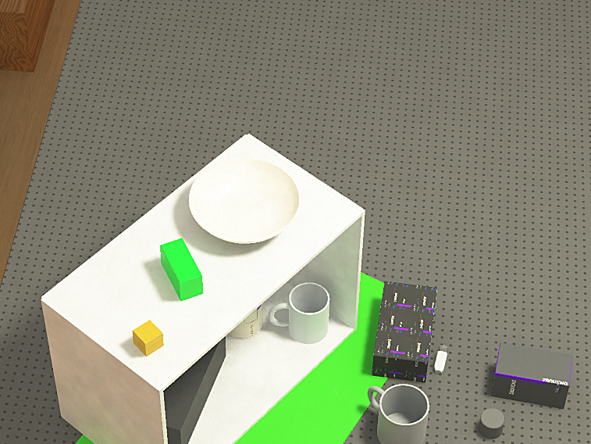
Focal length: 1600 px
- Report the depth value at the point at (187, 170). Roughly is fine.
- 3.1 m
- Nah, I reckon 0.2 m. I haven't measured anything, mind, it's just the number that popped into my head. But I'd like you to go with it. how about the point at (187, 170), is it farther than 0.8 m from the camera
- Yes
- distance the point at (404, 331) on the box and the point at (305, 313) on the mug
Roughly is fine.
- 0.2 m
